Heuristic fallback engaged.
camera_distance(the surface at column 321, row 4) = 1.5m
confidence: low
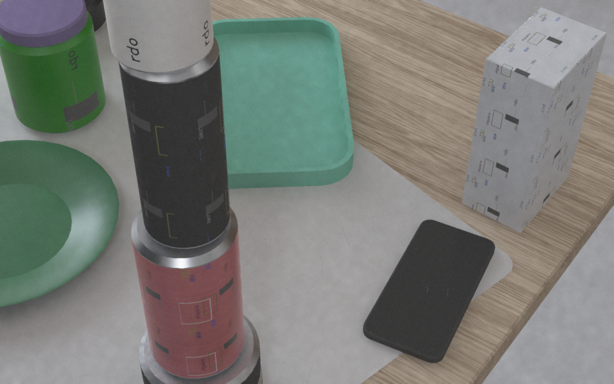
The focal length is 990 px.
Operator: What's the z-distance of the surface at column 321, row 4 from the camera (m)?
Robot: 1.123m
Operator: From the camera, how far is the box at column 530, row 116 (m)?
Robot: 0.789m
